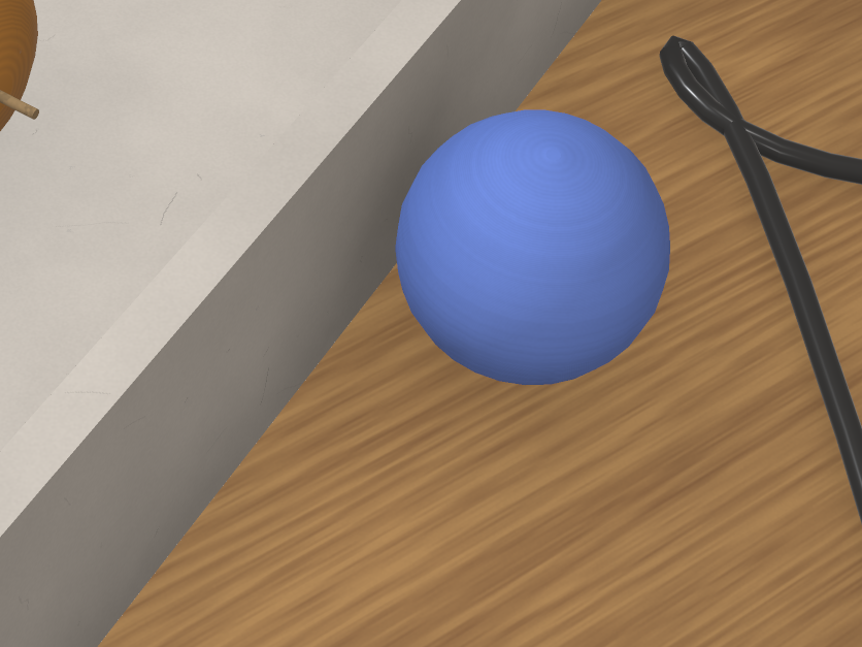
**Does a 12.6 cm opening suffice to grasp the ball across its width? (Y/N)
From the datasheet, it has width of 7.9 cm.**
Y

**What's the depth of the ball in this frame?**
about 55.1 cm

